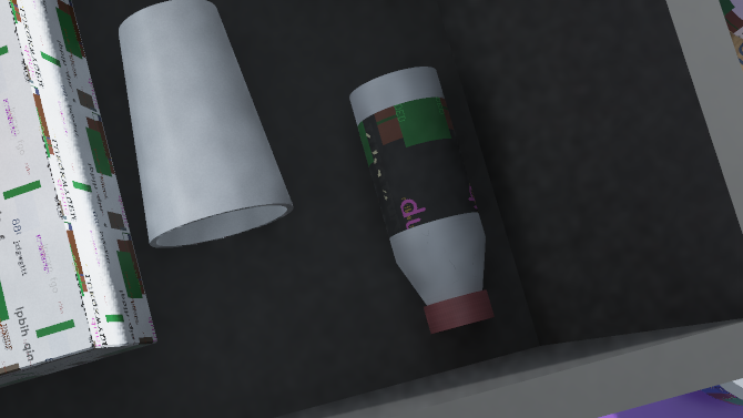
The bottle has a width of 4 cm.
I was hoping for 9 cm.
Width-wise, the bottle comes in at 4 cm.
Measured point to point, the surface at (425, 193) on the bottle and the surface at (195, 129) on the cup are 11 cm apart.
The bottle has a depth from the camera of 43 cm.
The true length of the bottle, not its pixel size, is 12 cm.
